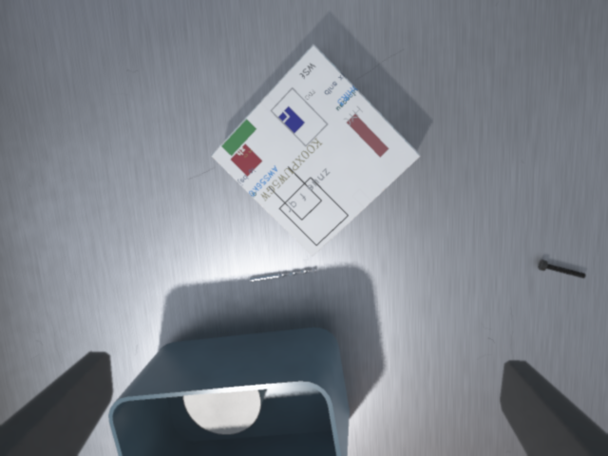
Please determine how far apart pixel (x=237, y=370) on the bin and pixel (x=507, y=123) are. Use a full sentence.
Going straight from pixel (x=237, y=370) on the bin to pixel (x=507, y=123) covers 240 mm.

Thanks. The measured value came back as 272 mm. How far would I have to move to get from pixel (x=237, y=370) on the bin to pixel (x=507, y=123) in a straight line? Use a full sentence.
Between pixel (x=237, y=370) on the bin and pixel (x=507, y=123), the distance is 272 mm.

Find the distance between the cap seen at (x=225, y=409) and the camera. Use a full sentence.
The camera sees the cap seen at (x=225, y=409) at a depth of 419 mm.

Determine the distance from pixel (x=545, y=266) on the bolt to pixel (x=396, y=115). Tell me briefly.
Pixel (x=545, y=266) on the bolt and pixel (x=396, y=115) are 162 mm apart.

